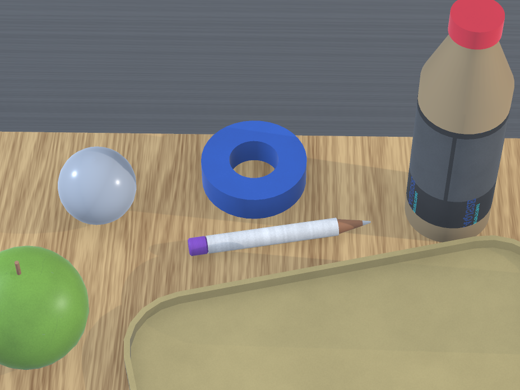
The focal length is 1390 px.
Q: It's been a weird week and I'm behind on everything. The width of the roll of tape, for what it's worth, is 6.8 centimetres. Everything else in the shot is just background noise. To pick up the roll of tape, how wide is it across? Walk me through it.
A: Real size ≈ 6.8 cm (given)
Answer: 6.8 cm
